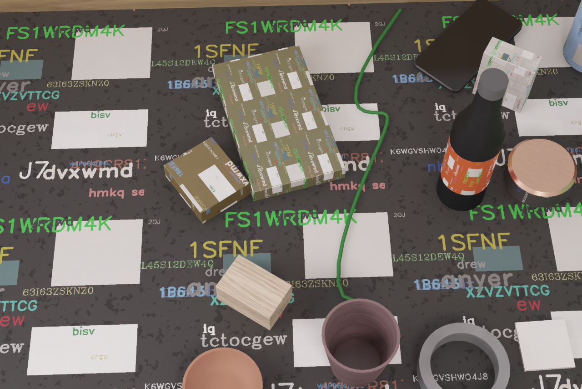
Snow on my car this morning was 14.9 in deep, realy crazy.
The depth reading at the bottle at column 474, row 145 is 41.9 in.
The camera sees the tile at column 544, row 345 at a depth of 43.2 in.
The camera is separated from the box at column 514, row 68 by 47.1 in.
